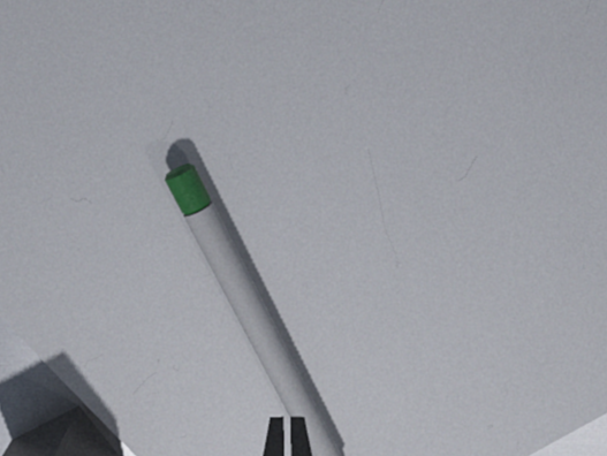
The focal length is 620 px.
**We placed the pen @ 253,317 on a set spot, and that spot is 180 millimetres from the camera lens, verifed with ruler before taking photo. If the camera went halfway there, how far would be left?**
90 millimetres.

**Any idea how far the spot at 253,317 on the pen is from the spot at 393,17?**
90 millimetres.

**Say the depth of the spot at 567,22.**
166 millimetres.

